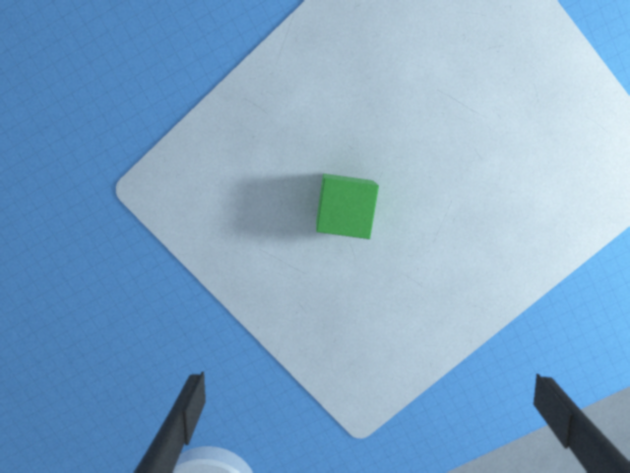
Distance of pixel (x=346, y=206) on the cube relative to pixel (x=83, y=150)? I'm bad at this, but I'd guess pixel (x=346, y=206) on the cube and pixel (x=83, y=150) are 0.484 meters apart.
The distance from pixel (x=346, y=206) on the cube to pixel (x=83, y=150) is 0.223 meters.
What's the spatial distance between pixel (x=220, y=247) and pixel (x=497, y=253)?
Between pixel (x=220, y=247) and pixel (x=497, y=253), the distance is 0.237 meters.
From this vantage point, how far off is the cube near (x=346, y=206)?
The camera is separated from the cube near (x=346, y=206) by 0.405 meters.
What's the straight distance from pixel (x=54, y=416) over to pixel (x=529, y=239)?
Measured in 3D, the distance from pixel (x=54, y=416) to pixel (x=529, y=239) is 0.45 meters.
